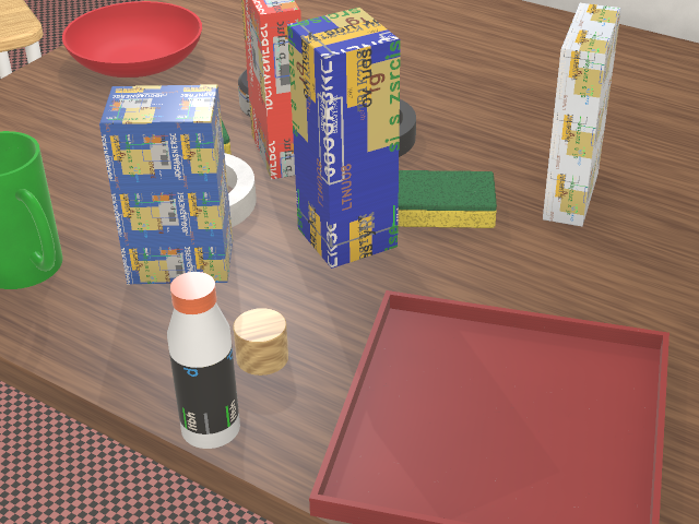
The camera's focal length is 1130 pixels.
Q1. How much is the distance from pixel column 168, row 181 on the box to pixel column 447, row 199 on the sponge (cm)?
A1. 26.2 cm

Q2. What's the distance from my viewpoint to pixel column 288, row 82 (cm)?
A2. 104.9 cm

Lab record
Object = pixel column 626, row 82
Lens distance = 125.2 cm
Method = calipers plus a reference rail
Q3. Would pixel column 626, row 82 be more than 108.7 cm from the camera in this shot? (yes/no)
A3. yes

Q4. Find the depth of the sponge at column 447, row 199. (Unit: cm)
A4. 103.1 cm

